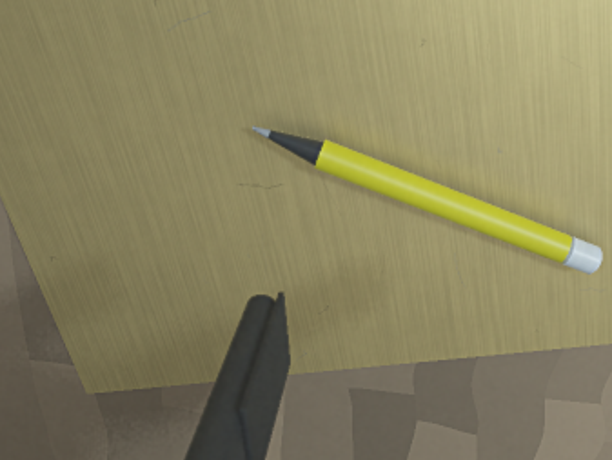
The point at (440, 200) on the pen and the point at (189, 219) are 73 mm apart.
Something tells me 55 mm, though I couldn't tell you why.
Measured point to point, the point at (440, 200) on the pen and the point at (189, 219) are 73 mm apart.
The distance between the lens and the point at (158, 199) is 209 mm.
